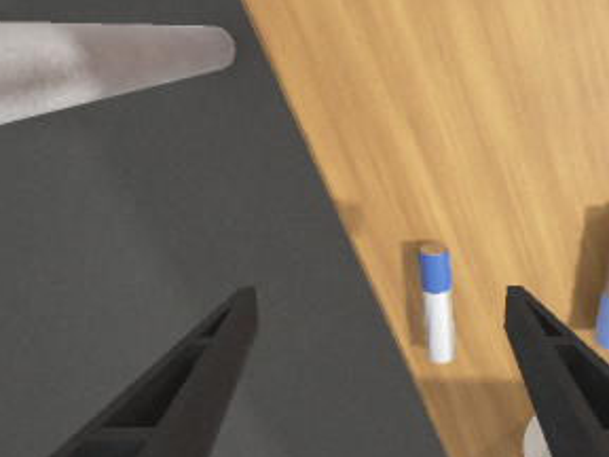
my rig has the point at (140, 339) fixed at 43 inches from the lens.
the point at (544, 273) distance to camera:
5 inches
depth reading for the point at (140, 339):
43 inches
